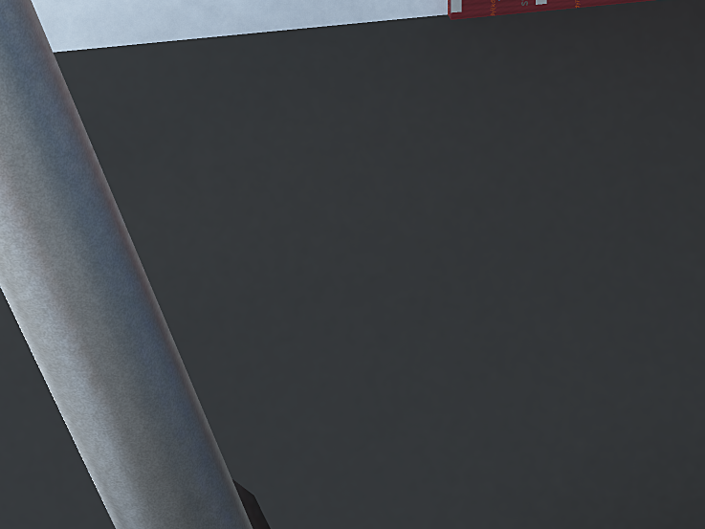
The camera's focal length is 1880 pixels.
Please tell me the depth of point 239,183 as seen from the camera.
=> 45.5 inches.
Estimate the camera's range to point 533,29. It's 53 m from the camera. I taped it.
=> It looks closer to 53.2 inches, so I'd double-check that 53 m.
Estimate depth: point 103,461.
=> 23.4 inches.
